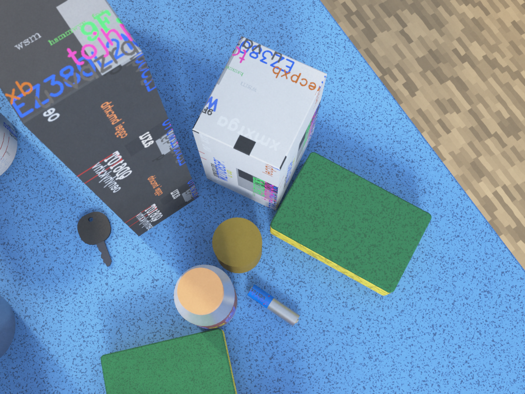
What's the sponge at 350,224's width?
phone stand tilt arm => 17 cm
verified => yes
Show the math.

Distance from the camera ≈ 52.7 cm
Edge pixels: (327, 265), (372, 182)
Size in pixels = √((372 - 327)² + (265 - 182)²) = 94 px
Focal length ≈ 670 px
Physical size = distance from the camera × size in pixels / focal length = 52.7 × 94 / 670 = 7.4 cm
